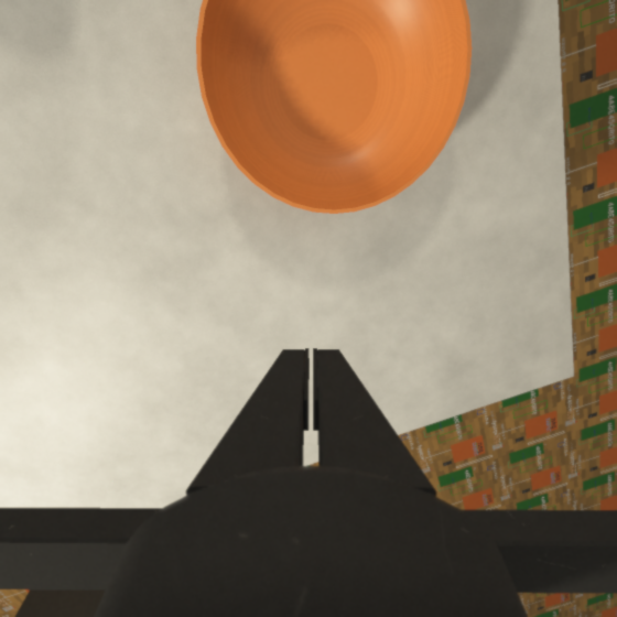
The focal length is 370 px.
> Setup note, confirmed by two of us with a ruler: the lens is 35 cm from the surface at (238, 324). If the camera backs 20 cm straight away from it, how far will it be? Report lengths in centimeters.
55 cm
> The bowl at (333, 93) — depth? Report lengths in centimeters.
28.3 cm
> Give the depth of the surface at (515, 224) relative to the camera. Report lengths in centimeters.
34.1 cm
